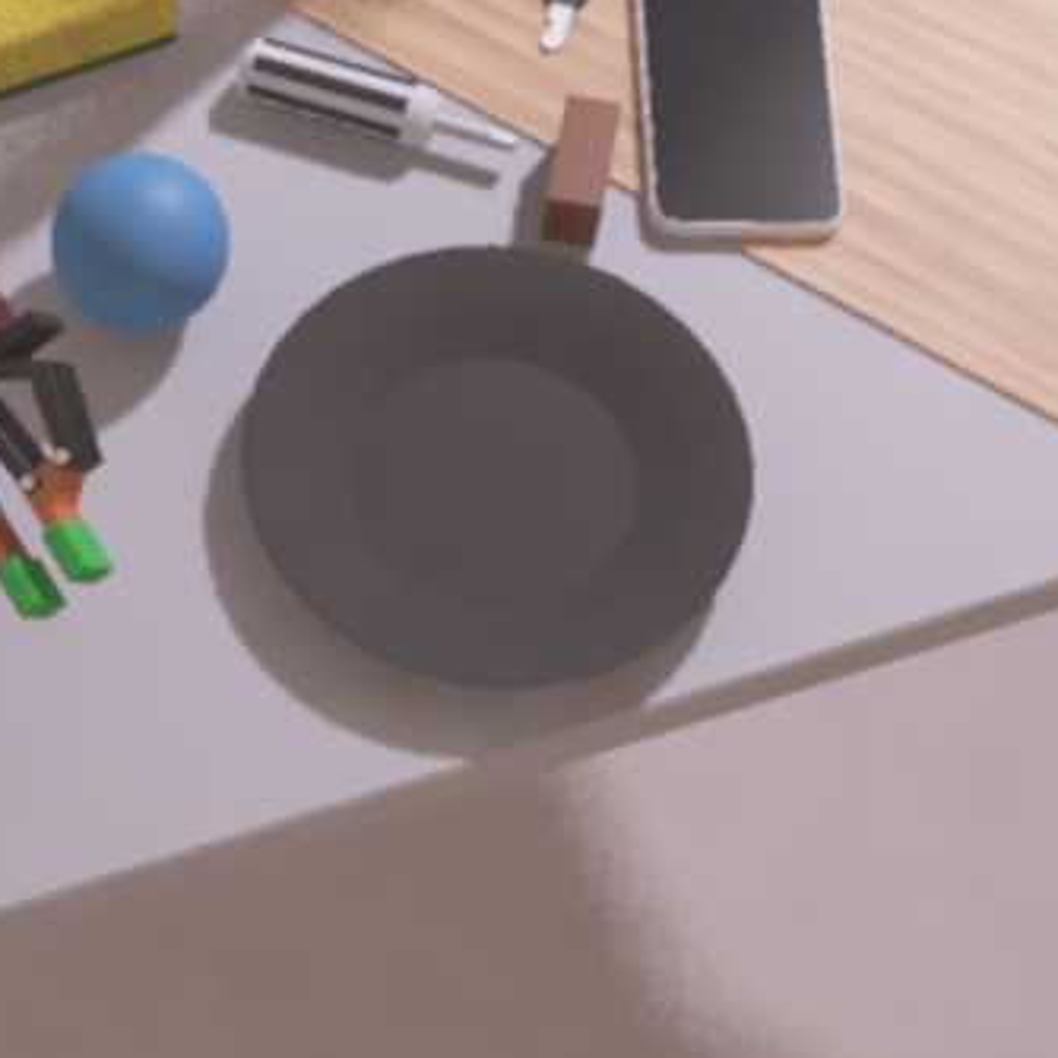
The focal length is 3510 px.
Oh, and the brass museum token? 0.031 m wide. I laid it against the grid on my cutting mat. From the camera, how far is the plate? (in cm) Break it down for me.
True size: about 18.4 cm
Edge pixels: (242, 467), (752, 467)
Apparent size = 752 - 242 = 510 px
Distance from the camera = focal length * true size / apparent size = 3510 * 18.4 / 510 = 126.6 cm
